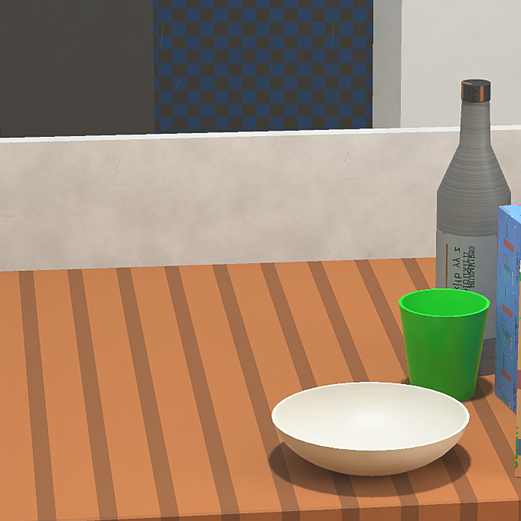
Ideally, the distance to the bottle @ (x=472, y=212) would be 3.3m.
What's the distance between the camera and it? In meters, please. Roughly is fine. 3m
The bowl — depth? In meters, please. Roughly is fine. 2.9m
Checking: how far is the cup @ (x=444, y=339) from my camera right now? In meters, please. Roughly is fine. 2.9m
